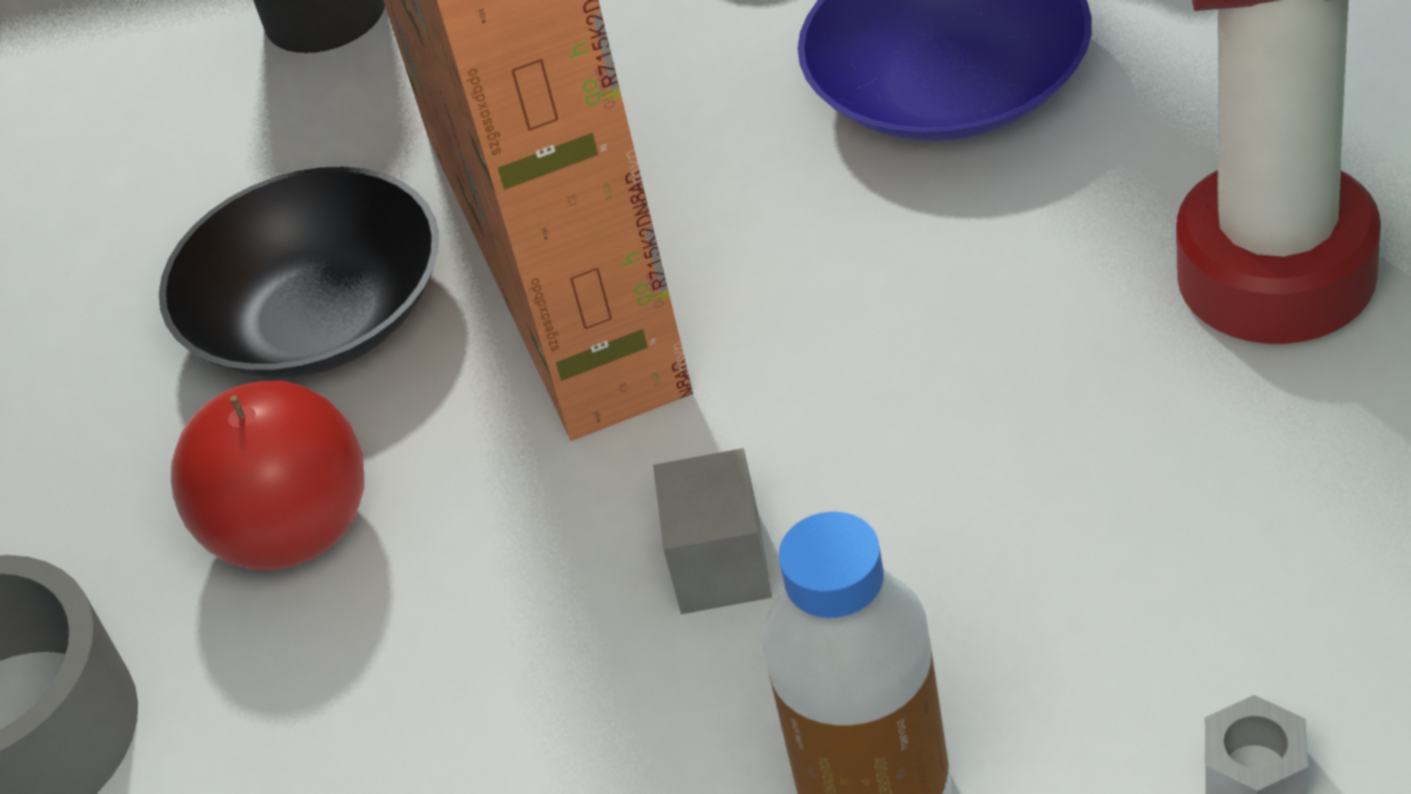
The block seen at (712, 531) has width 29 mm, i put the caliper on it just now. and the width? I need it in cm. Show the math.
Physical span ≈ 2.9 cm (from the question)
There's nothing to calculate: the width is 2.9 cm.
